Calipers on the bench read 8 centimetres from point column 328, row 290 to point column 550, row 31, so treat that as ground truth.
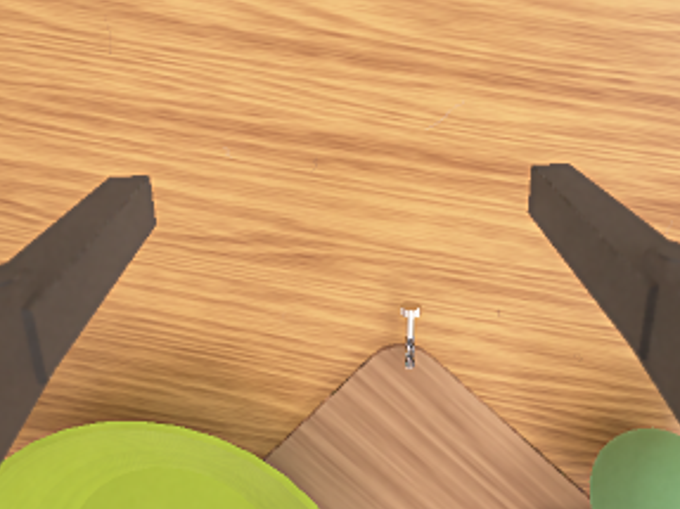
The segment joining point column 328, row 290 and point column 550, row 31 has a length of 8 centimetres.
